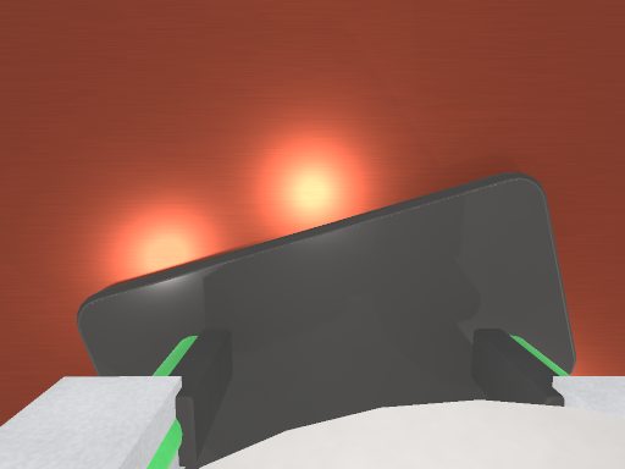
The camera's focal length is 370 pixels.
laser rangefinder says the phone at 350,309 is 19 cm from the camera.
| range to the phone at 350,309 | 19 cm |
